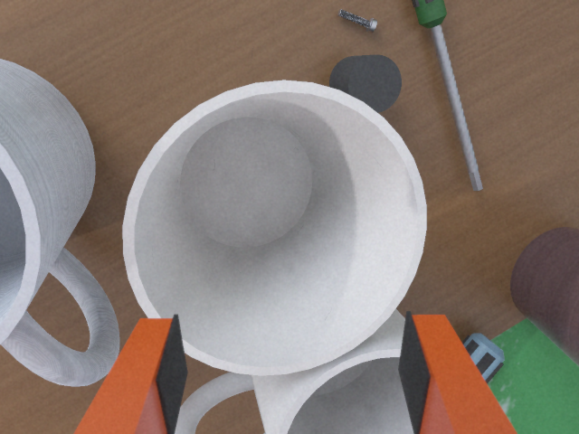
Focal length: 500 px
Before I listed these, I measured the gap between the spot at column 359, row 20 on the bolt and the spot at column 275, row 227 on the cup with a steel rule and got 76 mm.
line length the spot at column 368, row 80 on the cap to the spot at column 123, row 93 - 78 mm
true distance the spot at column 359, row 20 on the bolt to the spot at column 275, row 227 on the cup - 76 mm
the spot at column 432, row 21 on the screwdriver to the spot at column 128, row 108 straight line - 104 mm
